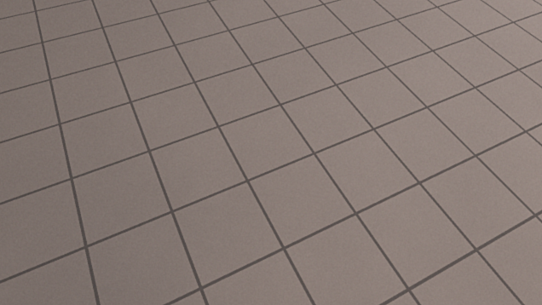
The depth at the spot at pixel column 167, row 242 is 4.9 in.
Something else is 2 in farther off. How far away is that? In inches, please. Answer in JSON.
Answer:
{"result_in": 6.9}
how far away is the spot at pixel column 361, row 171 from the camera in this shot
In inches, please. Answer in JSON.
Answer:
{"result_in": 5.7}
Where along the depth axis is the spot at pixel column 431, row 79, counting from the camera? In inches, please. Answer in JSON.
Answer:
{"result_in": 6.9}
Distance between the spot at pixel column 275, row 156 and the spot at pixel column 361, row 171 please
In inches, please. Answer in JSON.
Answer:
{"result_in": 1.4}
